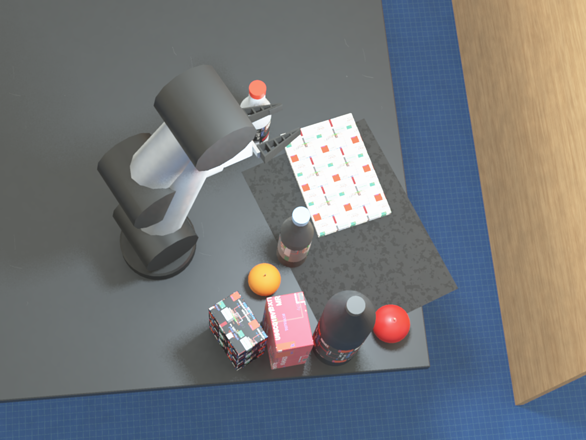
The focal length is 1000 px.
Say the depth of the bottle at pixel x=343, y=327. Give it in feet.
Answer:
5.4 ft
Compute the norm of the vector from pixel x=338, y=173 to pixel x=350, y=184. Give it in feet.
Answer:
0.1 ft
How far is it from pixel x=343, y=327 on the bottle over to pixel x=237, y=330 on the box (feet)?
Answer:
0.7 ft
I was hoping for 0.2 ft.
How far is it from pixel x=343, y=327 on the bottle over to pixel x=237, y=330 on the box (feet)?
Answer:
0.7 ft
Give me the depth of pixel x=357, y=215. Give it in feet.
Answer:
6.5 ft
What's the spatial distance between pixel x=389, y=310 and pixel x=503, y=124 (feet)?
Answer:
2.8 ft
